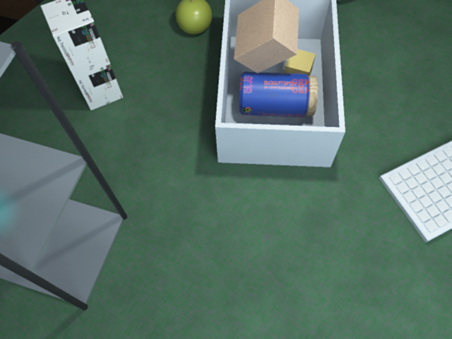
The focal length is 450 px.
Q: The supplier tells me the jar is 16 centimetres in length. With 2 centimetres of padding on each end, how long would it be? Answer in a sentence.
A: That would be 20 centimetres.
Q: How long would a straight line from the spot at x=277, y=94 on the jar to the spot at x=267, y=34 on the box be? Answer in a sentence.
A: I get 13 centimetres.
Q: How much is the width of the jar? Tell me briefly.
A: 8.9 centimetres
